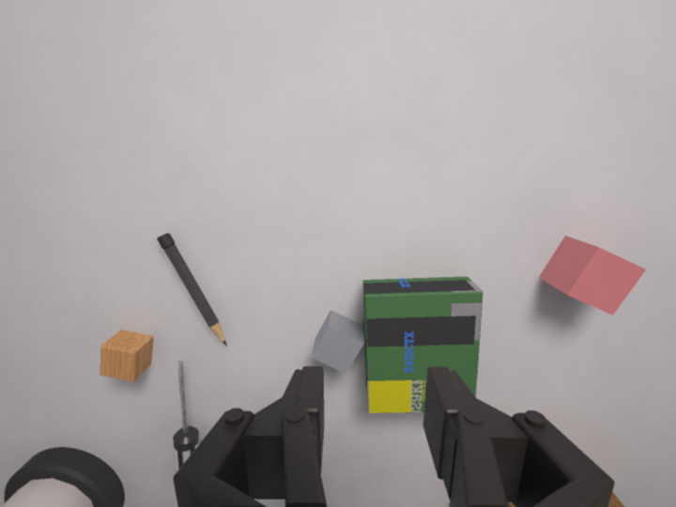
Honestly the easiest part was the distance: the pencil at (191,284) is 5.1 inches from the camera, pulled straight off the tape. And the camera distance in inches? 5.1
